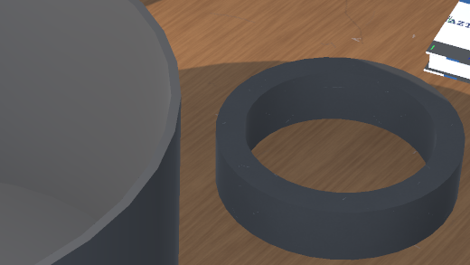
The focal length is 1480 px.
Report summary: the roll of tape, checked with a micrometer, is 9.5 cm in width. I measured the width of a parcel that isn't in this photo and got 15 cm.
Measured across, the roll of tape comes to 9.5 cm.
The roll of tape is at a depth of 54.7 cm.
